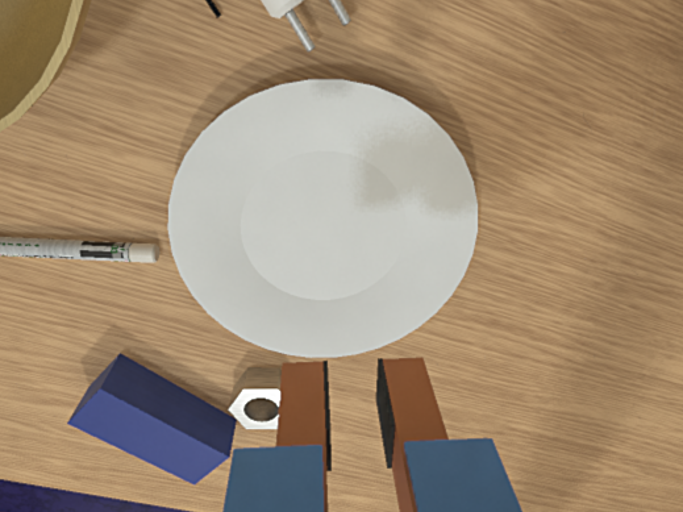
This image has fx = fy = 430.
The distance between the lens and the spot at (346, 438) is 34.3 cm.
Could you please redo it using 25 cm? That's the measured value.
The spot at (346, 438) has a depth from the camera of 25 cm.
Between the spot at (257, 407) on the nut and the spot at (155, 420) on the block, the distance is 4.9 cm.
